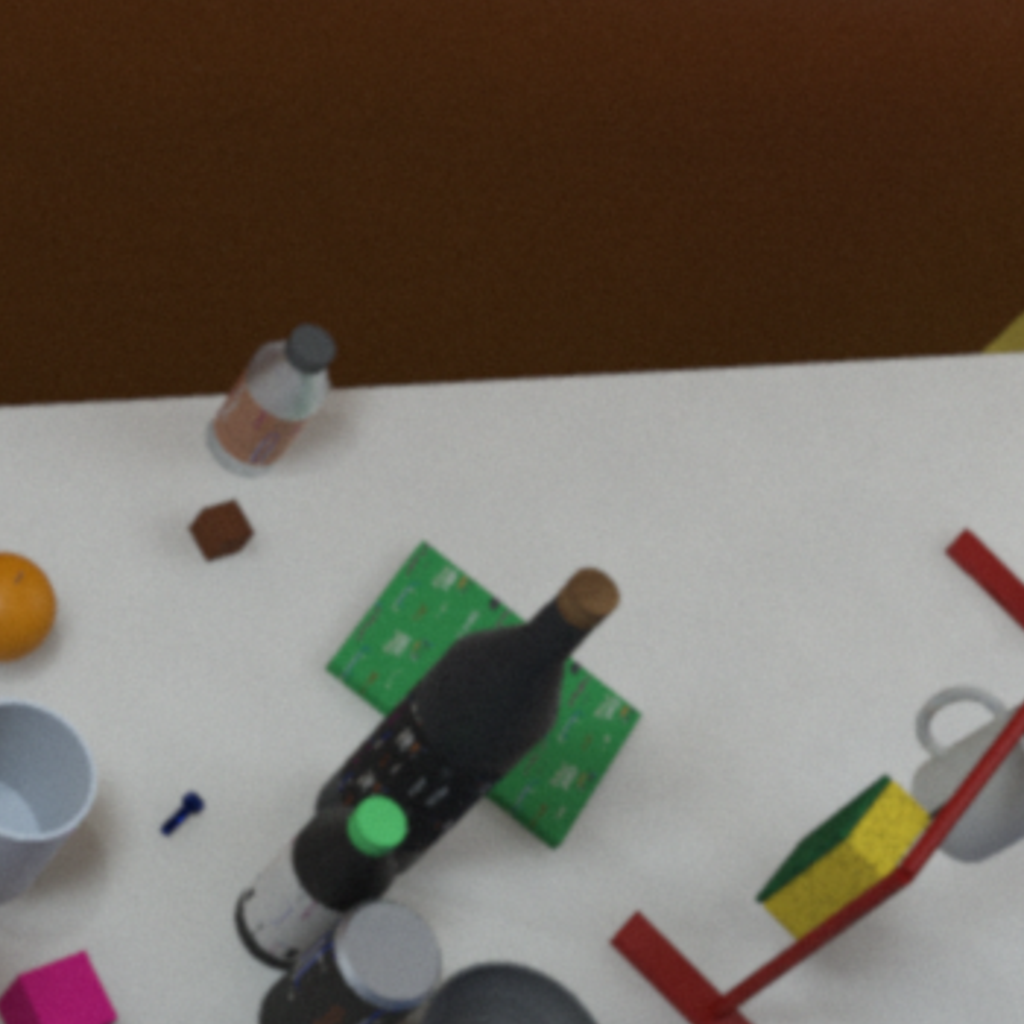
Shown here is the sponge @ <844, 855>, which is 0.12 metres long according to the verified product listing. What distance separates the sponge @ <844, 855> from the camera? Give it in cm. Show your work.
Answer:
Real span: about 12.0 cm (given)
Edges: (771, 913), (913, 801)
Span in the image = sqrt((913 - 771)^2 + (913 - 801)^2) = 181 px
Focal length: about 2670 px
Depth = focal length * real span / span in the image = 2670 * 12.0 / 181 = 177.0 cm
